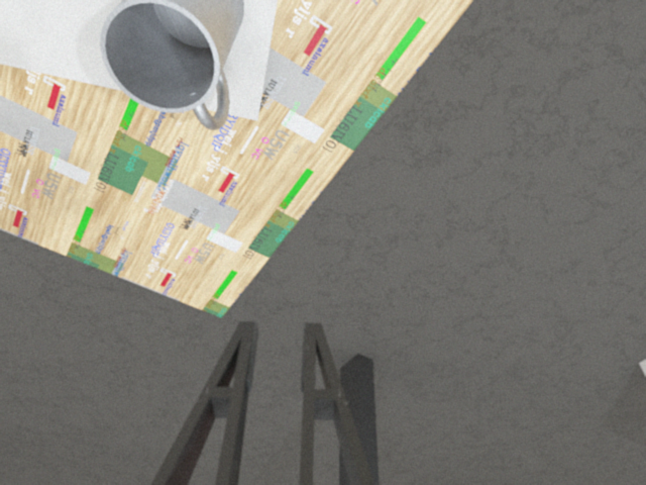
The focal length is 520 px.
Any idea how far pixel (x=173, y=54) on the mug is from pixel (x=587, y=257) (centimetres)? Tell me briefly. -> approx 140 cm
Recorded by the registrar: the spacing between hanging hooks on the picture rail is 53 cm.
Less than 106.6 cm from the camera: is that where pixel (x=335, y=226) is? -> nope
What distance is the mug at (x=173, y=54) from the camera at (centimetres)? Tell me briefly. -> About 39.8 cm.
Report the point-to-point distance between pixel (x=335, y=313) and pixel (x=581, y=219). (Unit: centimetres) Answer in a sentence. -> That's roughly 77.5 cm.
